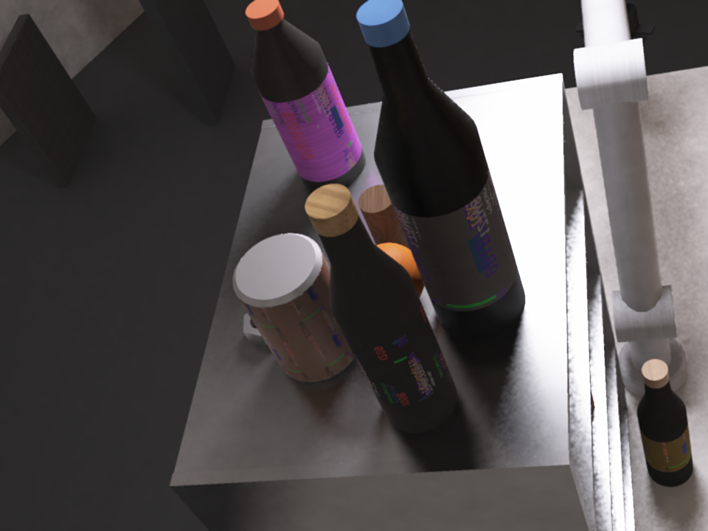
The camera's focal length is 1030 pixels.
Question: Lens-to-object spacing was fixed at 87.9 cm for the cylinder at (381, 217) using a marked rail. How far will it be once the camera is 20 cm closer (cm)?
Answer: 67.9

